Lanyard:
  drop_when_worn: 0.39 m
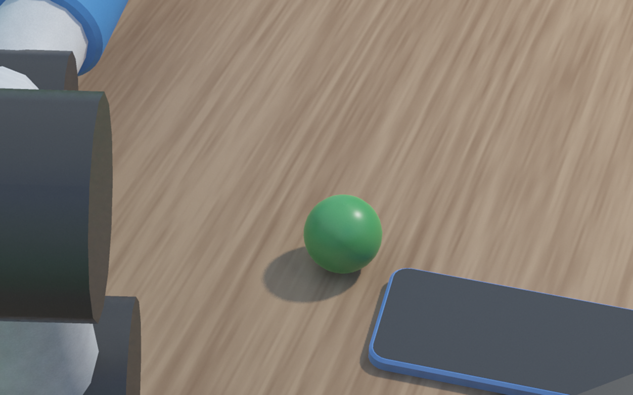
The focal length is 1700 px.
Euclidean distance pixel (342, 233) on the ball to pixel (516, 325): 0.103 m.
